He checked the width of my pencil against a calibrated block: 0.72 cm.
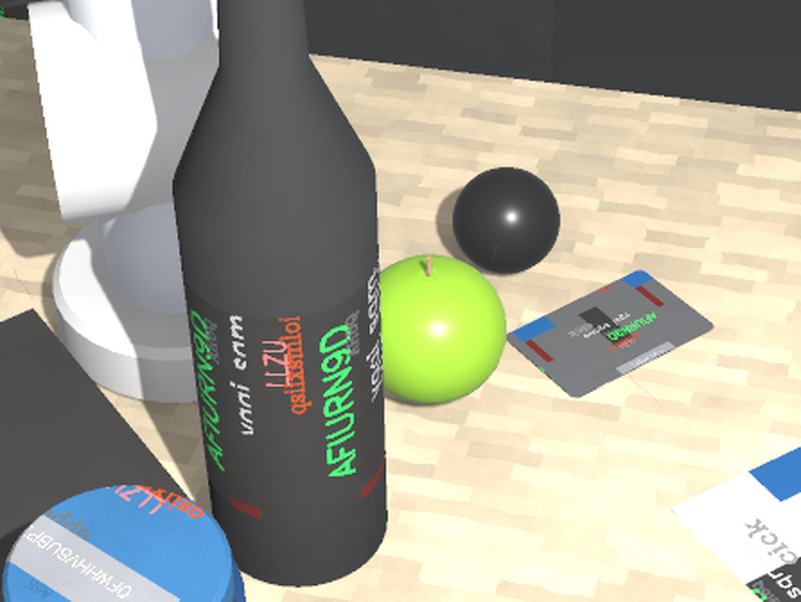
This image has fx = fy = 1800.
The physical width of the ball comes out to 5.1 cm.
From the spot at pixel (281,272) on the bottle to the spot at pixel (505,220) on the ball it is 24.9 cm.
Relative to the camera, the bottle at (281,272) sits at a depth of 65 cm.
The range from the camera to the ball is 86.9 cm.
